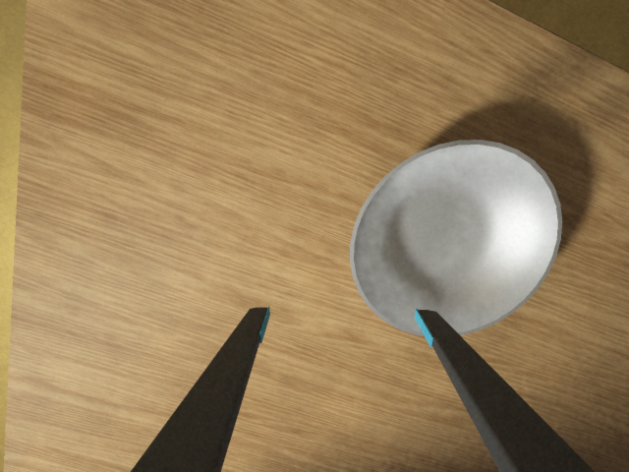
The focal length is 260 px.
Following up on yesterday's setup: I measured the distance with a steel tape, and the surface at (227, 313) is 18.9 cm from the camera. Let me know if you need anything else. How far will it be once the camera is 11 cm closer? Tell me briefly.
Going by the figure you gave, it's 7.9 cm.
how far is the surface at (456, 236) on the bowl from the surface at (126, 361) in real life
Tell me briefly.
Straight line: 25.8 cm.
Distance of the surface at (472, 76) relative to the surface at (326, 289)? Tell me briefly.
15.3 cm
